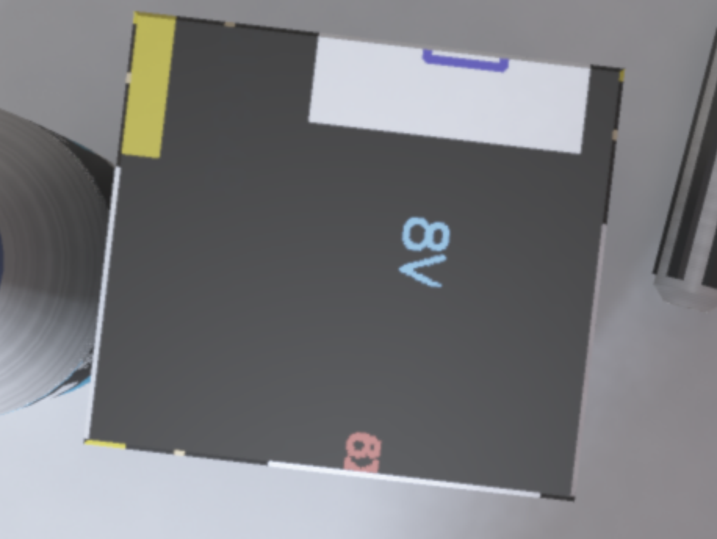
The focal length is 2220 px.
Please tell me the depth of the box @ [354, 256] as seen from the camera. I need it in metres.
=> Maybe 0.351 metres.
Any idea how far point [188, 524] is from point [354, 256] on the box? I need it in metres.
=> It's about 0.138 metres.
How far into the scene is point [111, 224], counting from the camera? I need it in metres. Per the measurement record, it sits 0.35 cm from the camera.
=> Roughly 0.351 metres. The 0.35 cm figure must have the wrong number or unit.
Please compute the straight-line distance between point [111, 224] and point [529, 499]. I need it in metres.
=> They're about 0.151 metres apart.
